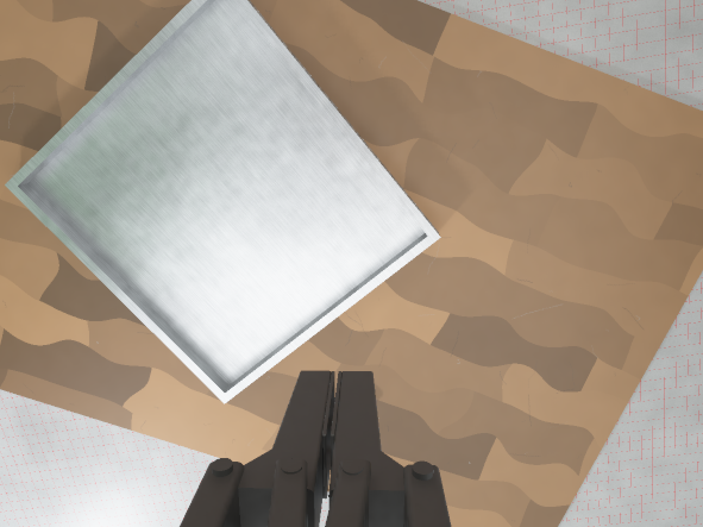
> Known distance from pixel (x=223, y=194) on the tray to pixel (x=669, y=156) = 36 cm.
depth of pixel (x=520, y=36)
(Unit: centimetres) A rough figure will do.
About 42 cm
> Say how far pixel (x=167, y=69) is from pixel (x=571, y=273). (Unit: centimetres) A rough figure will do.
About 37 cm
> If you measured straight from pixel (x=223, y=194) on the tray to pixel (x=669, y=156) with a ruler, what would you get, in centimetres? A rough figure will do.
36 cm
